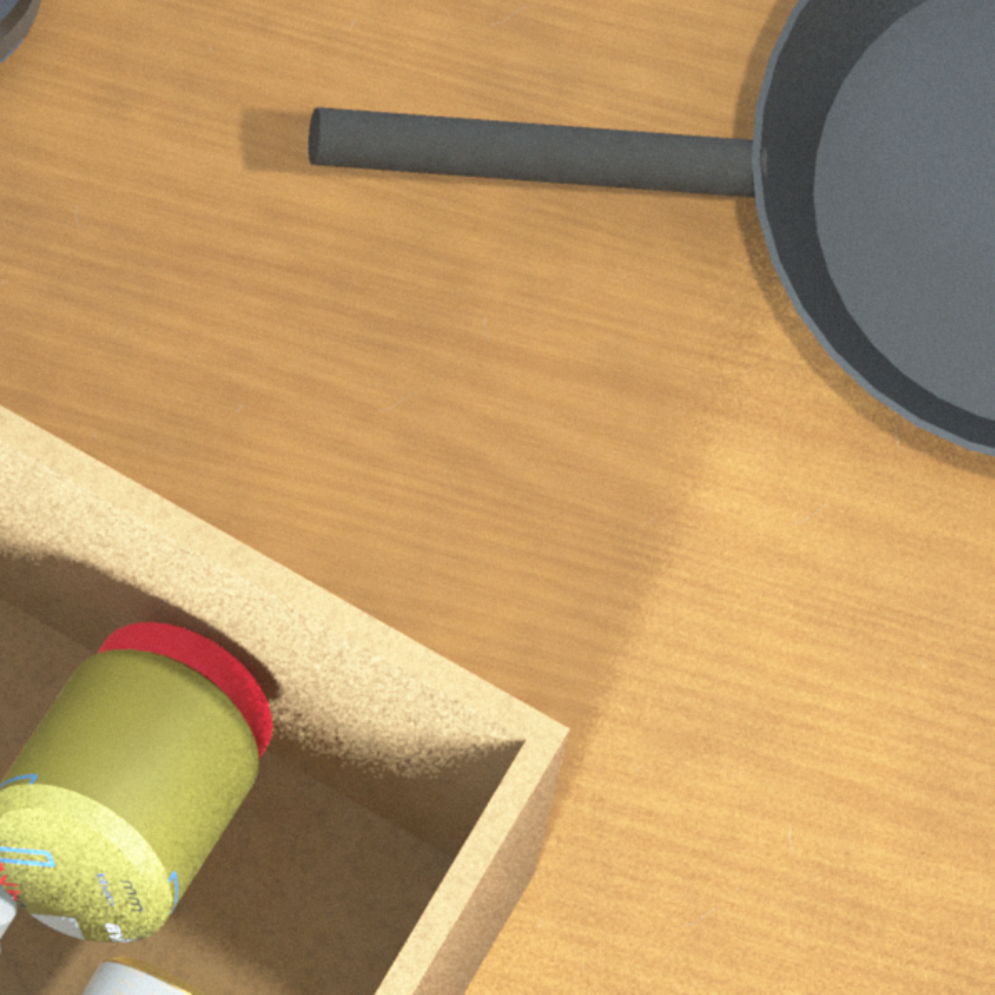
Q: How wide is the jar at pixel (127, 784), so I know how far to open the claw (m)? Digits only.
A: 0.07
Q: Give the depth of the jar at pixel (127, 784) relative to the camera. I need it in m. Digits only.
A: 2.52
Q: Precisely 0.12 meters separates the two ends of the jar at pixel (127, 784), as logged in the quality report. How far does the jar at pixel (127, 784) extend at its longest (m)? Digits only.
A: 0.12
